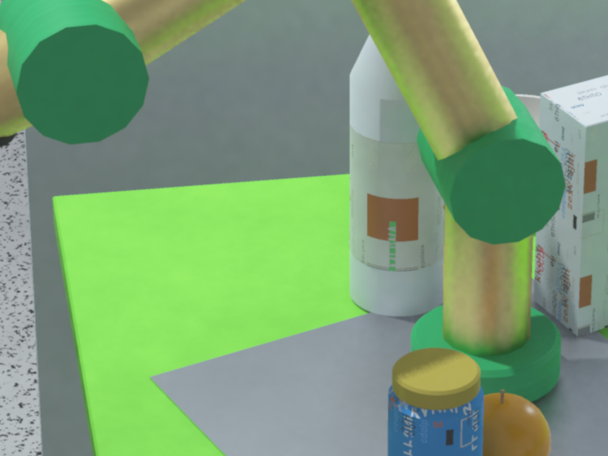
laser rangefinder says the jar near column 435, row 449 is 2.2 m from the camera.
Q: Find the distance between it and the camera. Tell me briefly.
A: 2.2 m.
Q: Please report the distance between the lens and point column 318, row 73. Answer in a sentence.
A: That's 2.9 m.
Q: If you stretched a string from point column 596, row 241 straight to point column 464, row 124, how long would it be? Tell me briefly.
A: Straight line: 0.2 m.
